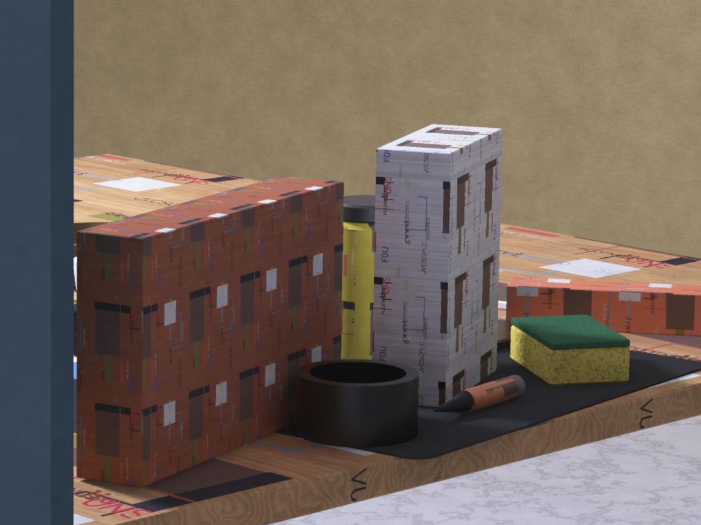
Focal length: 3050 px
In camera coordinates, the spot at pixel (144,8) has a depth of 6.91 m.
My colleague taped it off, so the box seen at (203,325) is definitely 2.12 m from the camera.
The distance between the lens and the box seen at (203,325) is 2.12 m.
